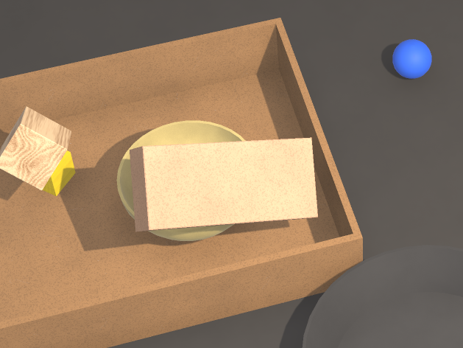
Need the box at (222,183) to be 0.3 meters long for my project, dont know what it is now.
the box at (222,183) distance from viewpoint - 1.39 meters.
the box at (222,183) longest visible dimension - 0.18 meters.
